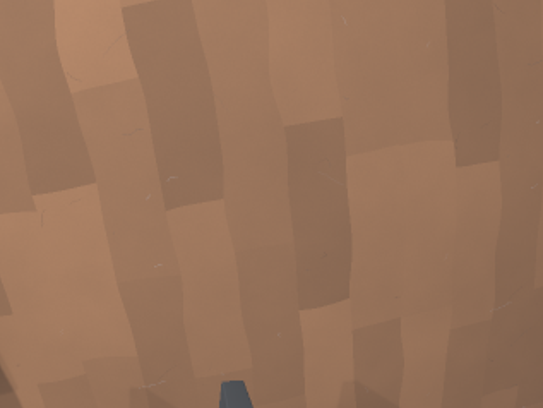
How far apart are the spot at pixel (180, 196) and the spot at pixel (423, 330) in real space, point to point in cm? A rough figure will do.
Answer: about 12 centimetres
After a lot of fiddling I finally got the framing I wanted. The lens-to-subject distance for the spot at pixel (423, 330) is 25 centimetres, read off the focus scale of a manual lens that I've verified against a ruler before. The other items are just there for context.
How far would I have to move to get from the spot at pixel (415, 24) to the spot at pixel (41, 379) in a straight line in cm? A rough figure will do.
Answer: about 20 centimetres
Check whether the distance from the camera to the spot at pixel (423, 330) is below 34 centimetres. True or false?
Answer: true
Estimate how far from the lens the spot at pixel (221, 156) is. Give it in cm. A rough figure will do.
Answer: about 20 centimetres
